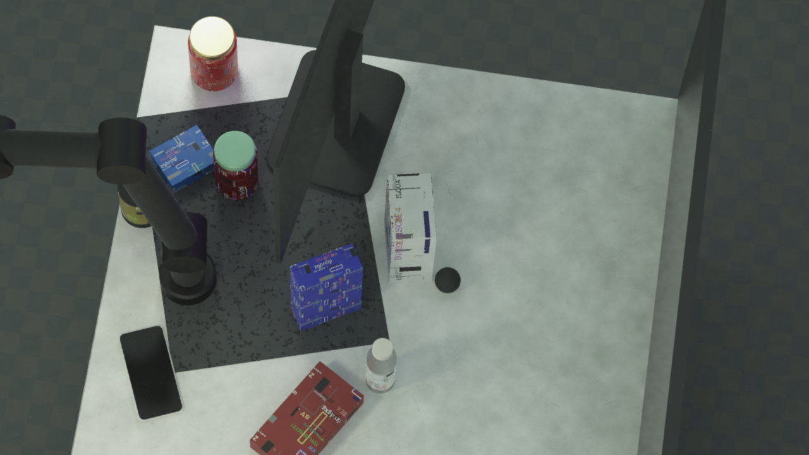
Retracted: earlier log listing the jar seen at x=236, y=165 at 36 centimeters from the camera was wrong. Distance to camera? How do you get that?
Physical size ≈ 6.5 cm
Edges: (214, 166), (257, 164)
Apparent size = √((257 - 214)² + (166 - 164)²) = 43 px
Focal length ≈ 2880 px
Distance = focal length · physical size / apparent size = 2880 · 6.5 / 43 = 435.3 cm
